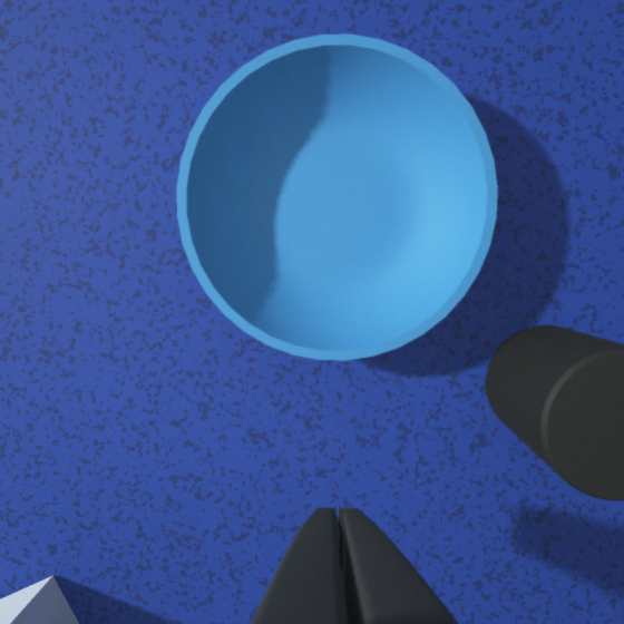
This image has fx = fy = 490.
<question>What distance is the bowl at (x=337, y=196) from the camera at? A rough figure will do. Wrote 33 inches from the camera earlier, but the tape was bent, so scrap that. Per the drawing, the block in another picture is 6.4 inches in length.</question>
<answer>6 inches</answer>
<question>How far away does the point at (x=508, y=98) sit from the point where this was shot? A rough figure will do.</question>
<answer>6 inches</answer>
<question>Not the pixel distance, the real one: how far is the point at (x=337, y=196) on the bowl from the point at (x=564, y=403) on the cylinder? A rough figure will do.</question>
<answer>4 inches</answer>
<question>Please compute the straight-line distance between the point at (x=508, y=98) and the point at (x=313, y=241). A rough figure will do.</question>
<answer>3 inches</answer>
